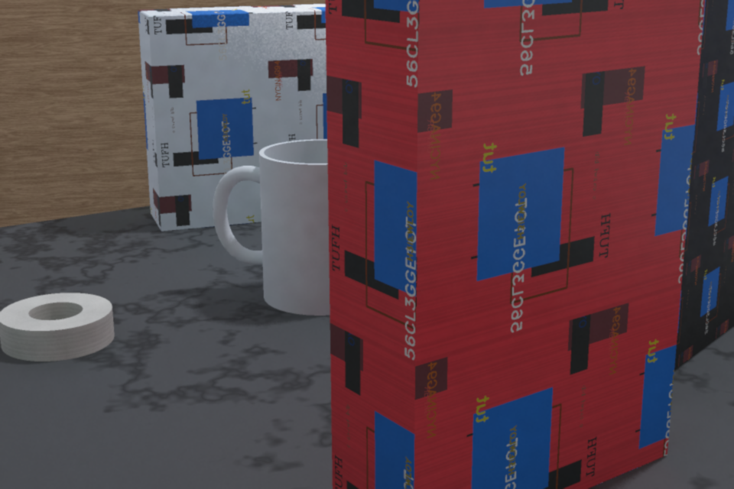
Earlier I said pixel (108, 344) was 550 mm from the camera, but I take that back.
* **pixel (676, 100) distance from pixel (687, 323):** 196 mm.
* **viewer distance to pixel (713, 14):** 575 mm.
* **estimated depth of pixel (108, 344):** 664 mm.
